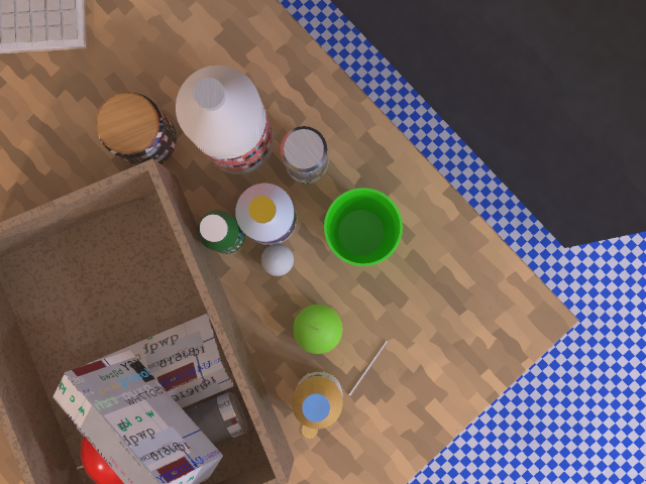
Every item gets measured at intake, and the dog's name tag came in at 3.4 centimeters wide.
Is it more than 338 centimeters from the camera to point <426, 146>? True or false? false
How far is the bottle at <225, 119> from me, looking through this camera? 107.4 centimeters
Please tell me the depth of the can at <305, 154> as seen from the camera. 121 centimeters
